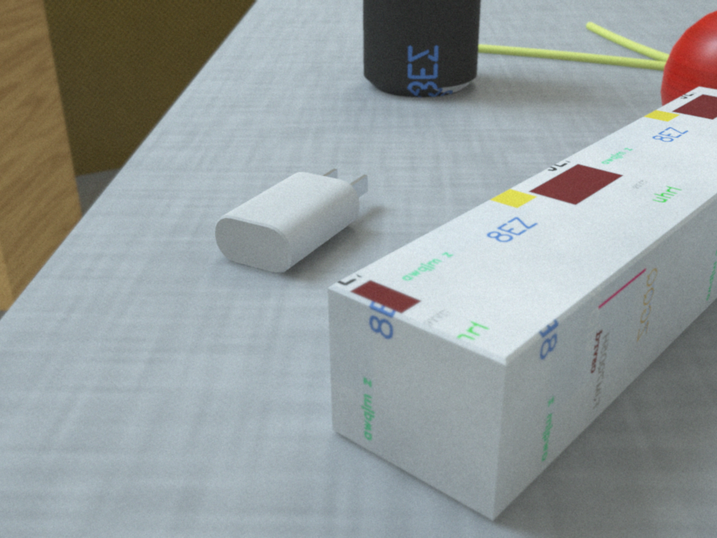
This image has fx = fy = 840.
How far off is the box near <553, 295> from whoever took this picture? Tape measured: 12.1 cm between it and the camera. 12.1 cm.
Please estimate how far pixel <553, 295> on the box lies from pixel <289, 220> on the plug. 7.9 cm.
